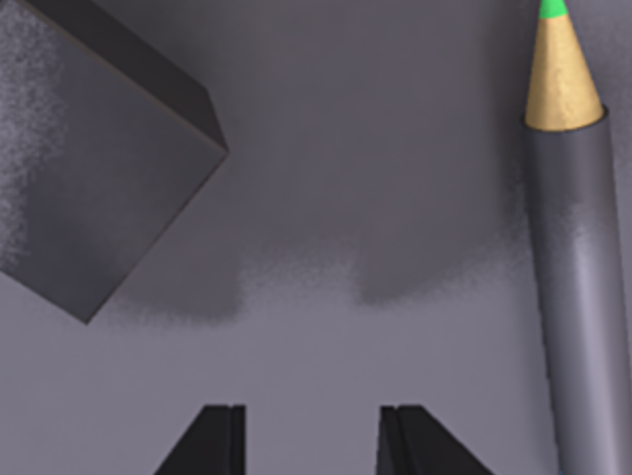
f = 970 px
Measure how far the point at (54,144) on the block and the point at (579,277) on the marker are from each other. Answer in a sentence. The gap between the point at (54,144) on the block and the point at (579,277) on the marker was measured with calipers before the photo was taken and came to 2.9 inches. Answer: Measured in 3D, the distance from the point at (54,144) on the block to the point at (579,277) on the marker is 2.9 inches.
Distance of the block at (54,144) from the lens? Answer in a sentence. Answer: The distance from the camera to the block at (54,144) is 3.8 inches.
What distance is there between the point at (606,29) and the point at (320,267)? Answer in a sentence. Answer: A string stretched from the point at (606,29) to the point at (320,267) would measure 2 inches.
